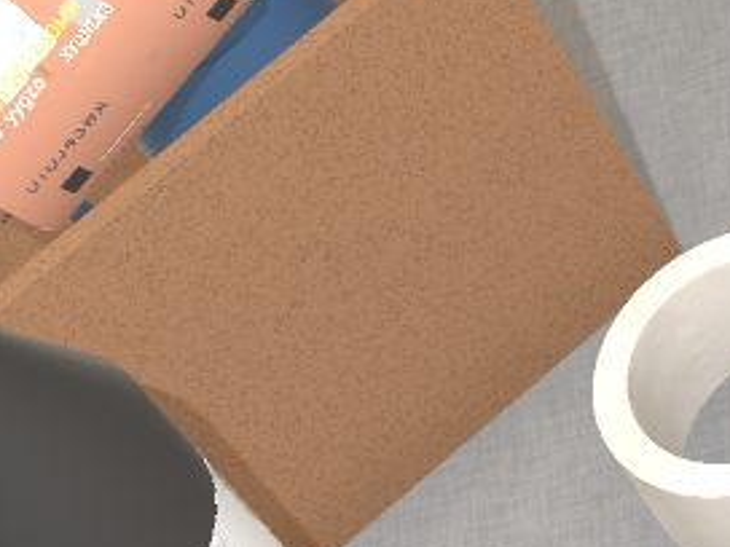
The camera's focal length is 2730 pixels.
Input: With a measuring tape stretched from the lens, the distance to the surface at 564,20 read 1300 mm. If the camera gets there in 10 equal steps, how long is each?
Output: 130 mm
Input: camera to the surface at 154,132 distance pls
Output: 1229 mm
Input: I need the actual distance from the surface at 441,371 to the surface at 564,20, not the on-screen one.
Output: 236 mm
